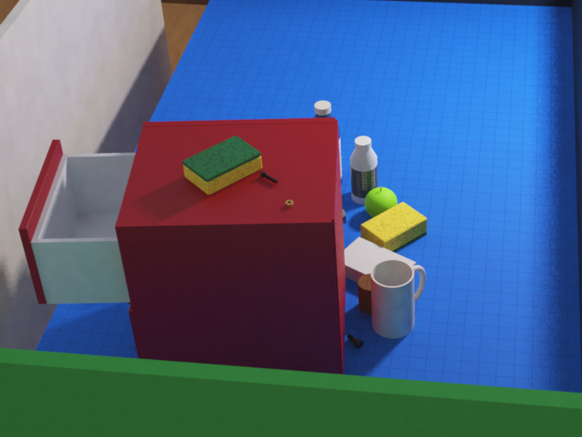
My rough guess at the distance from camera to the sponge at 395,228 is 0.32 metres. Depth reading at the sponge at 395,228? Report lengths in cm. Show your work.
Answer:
True size ≈ 7.5 cm
Endpoints: (384, 211), (404, 246)
Size in pixels = √((404 - 384)² + (246 - 211)²) = 40 px
Focal length ≈ 1150 px
Distance from the camera = focal length × true size / size in pixels = 1150 × 7.5 / 40 = 215.6 cm
